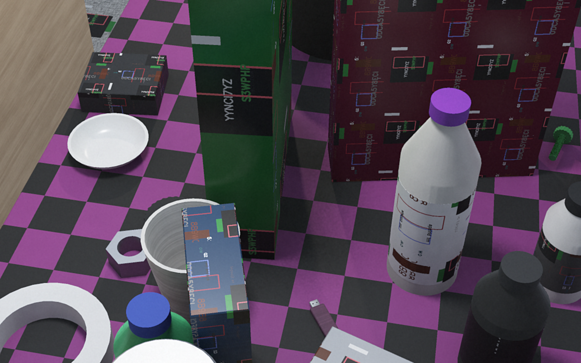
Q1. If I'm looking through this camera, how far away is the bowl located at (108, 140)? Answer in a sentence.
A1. The camera is 91.4 cm from the bowl located at (108, 140).

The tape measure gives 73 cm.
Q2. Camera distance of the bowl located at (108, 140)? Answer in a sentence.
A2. The stated value is 73 cm.

